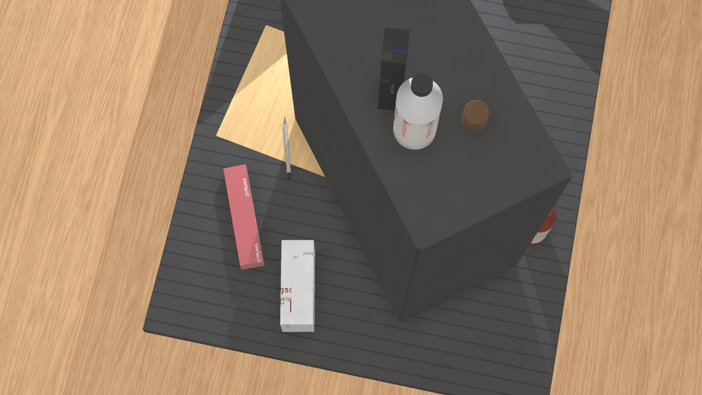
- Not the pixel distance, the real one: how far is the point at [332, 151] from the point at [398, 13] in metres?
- about 0.36 m
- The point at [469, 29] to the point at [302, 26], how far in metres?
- about 0.26 m
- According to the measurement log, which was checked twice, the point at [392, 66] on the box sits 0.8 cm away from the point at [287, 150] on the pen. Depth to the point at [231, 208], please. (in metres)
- about 2.29 m
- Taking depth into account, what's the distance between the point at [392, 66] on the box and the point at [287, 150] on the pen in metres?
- About 0.8 m, going by the photo. Is 0.8 cm a typo?
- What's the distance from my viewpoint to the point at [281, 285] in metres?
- about 2.2 m
